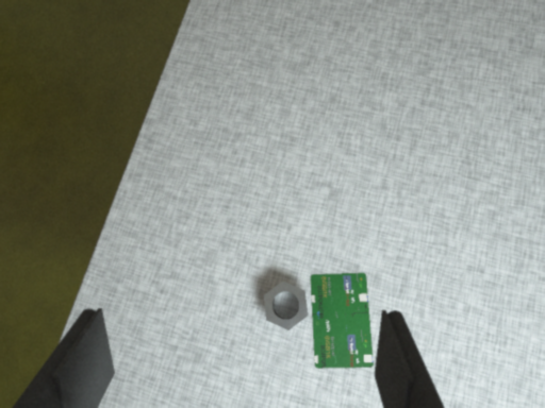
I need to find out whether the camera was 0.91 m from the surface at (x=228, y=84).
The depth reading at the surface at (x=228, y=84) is 0.44 m.
